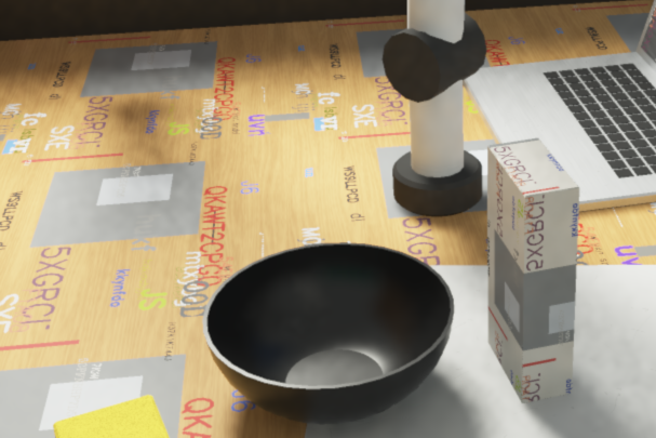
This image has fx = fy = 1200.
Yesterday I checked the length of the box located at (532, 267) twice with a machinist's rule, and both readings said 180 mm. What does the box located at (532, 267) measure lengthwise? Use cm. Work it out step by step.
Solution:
True size = 18.0 cm (given)
So the length is 18.0 cm.
